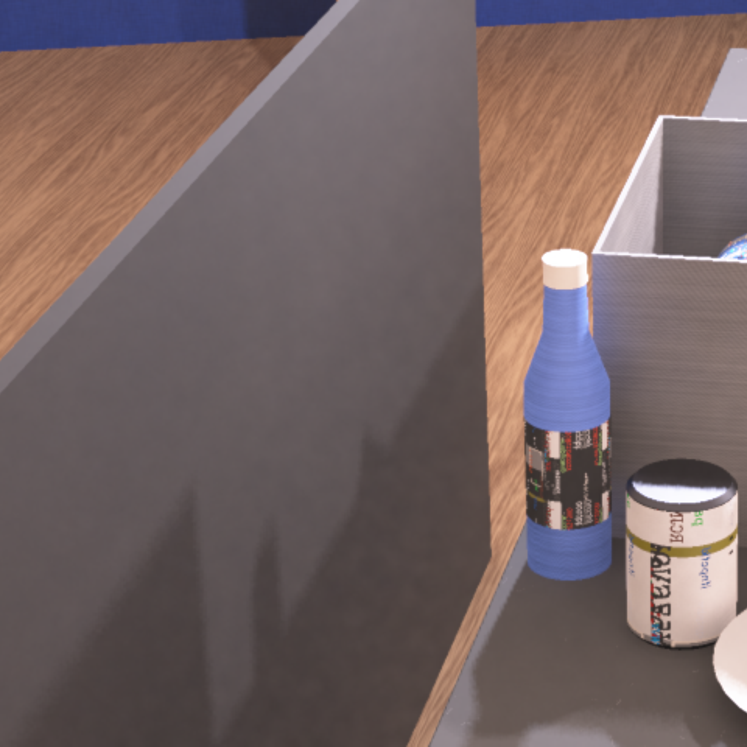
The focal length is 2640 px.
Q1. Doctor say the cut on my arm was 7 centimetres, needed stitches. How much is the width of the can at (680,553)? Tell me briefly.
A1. In reality, the can at (680,553) is 7 centimetres wide.

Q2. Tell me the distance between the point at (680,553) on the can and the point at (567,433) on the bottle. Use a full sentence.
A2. Taking depth into account, the point at (680,553) on the can and the point at (567,433) on the bottle are 13 centimetres apart.

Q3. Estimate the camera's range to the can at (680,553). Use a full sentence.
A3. The distance between the lens and the can at (680,553) is 173 centimetres.

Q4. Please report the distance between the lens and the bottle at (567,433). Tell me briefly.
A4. The camera depth at the bottle at (567,433) is 180 centimetres.

